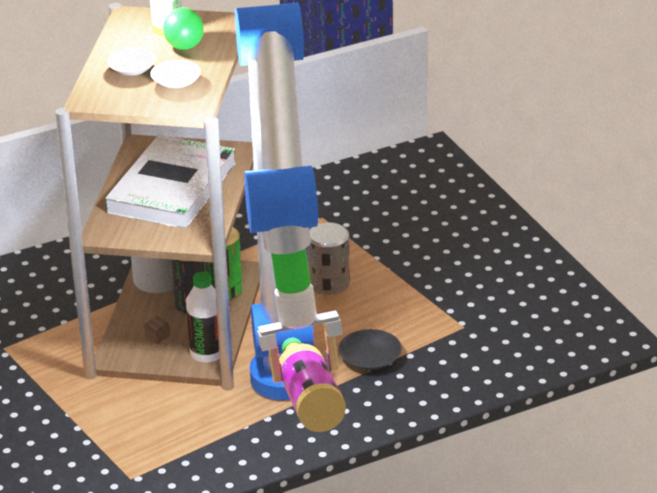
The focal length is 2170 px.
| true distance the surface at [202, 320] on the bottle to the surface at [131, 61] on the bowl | 0.45m |
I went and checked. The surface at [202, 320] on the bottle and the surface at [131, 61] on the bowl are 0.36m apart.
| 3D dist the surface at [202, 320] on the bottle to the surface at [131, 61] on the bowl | 0.36m |
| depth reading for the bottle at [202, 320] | 2.87m |
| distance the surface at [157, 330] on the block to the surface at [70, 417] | 0.18m |
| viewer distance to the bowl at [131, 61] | 2.77m |
